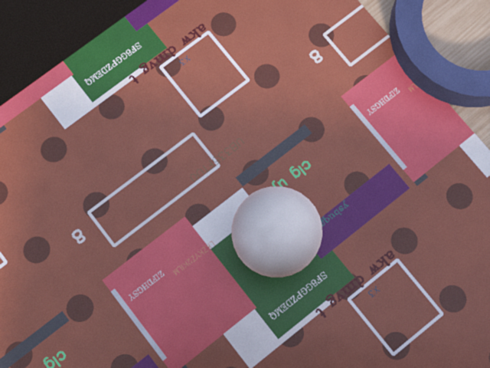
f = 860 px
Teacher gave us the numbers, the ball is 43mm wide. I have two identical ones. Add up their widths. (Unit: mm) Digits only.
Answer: 86
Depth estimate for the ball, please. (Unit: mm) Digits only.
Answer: 400
